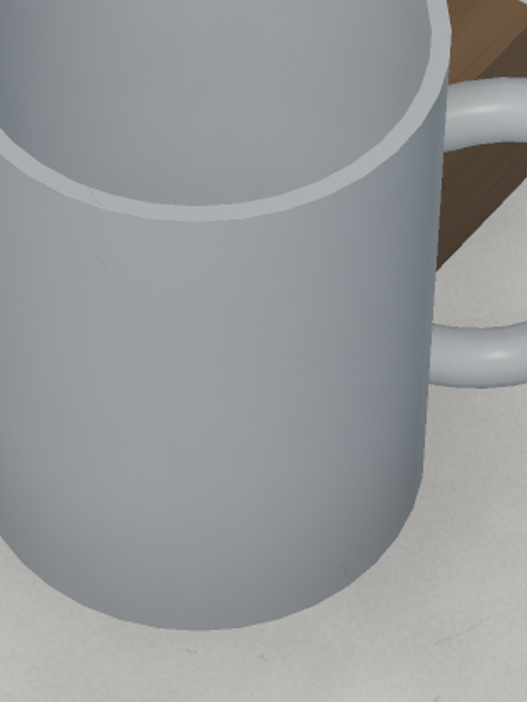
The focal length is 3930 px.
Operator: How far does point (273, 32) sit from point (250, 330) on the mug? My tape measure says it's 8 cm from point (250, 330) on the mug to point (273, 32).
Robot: It comes to 8 cm.
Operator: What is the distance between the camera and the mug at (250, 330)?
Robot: 66 cm.
